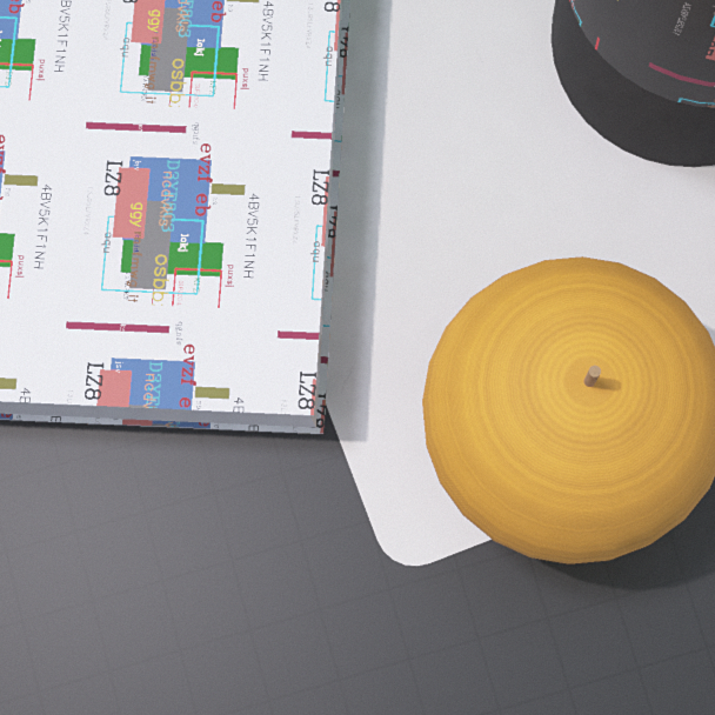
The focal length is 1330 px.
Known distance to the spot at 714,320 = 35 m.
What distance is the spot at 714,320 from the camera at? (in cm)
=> Roughly 35.3 centimeters. The 35 m figure must have the wrong number or unit.
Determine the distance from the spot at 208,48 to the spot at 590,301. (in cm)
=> It comes to 12.5 centimeters.
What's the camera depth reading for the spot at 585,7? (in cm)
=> Looks like 32.1 centimeters.
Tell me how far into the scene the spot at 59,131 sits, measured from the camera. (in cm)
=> The depth is 34.6 centimeters.
